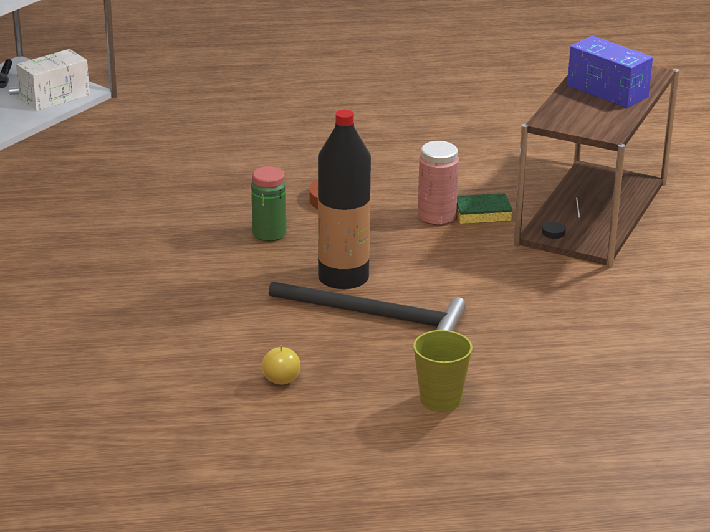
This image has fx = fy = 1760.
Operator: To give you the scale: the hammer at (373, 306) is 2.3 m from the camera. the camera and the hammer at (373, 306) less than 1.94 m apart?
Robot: No
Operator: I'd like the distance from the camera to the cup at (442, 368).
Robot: 2.08 m
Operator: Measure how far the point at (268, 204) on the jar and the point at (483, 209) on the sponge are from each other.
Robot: 0.31 m
